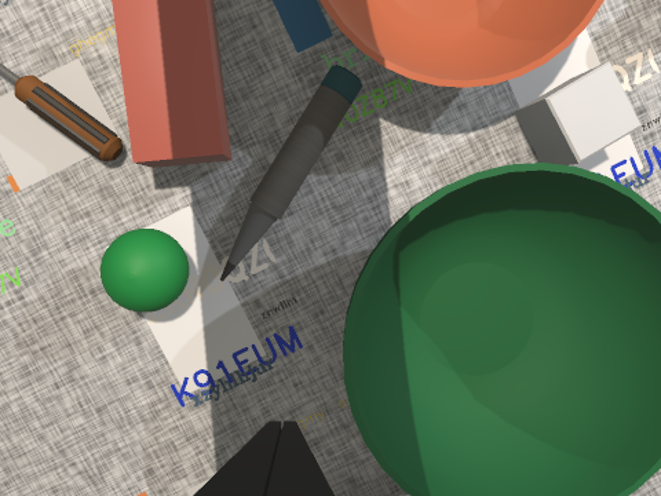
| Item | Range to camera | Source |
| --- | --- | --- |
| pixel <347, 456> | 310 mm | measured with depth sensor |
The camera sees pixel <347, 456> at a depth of 310 mm.
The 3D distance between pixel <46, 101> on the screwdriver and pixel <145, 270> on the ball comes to 111 mm.
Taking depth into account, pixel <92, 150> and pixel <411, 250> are 187 mm apart.
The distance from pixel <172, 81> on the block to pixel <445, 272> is 188 mm.
